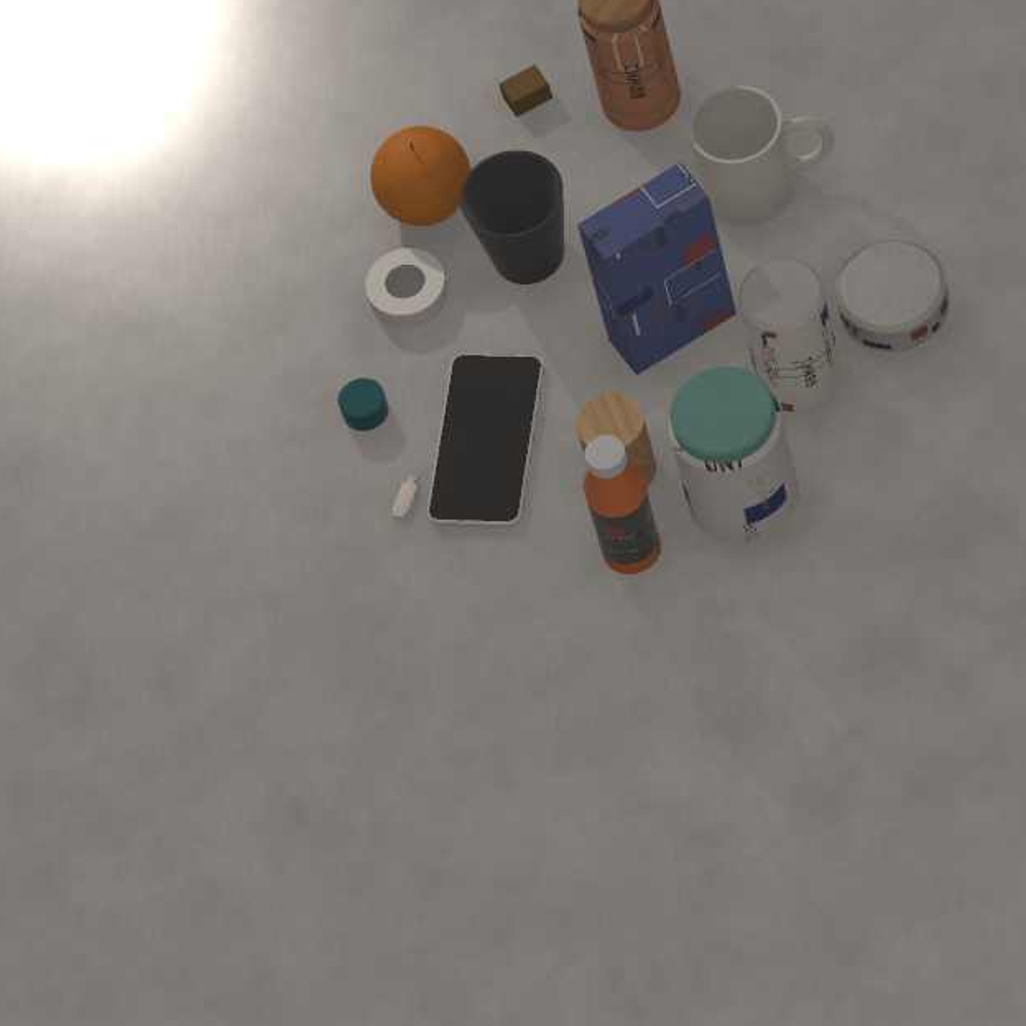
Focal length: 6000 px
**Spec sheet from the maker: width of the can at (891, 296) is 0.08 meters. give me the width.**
0.08 meters

